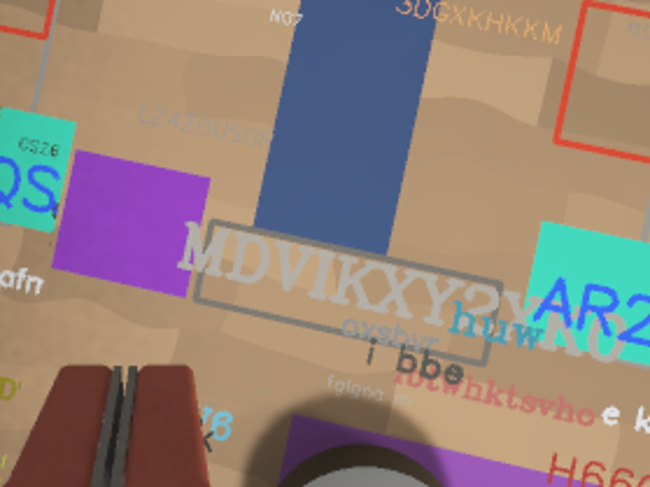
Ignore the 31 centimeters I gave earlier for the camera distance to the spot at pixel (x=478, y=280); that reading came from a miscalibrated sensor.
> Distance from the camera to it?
25.4 centimeters.
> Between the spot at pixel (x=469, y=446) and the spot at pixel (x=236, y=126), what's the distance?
10.9 centimeters.
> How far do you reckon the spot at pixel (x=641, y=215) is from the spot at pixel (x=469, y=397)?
6.8 centimeters.
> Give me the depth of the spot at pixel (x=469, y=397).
25.6 centimeters.
